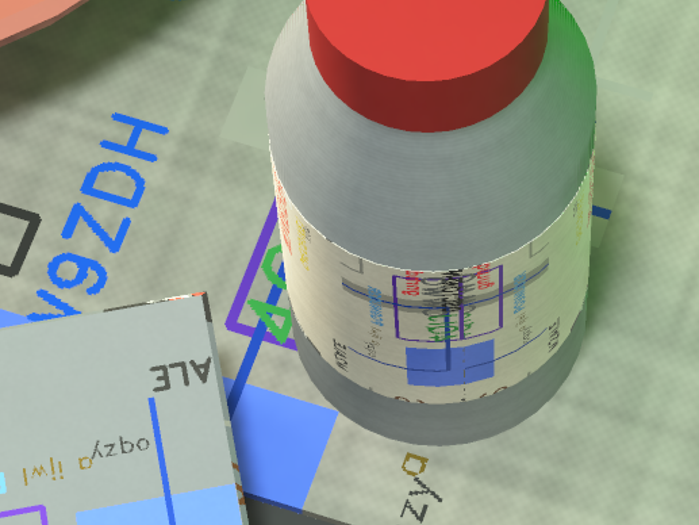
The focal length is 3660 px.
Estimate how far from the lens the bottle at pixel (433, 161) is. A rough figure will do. Approximately 18 in.
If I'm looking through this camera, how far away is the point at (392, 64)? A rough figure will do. Approximately 17 in.
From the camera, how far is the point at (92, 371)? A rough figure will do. Approximately 19 in.
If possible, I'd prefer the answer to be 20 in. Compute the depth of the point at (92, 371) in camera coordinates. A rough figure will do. Approximately 19 in.
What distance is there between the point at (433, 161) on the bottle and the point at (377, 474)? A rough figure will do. Approximately 3 in.
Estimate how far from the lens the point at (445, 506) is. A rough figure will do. Approximately 20 in.
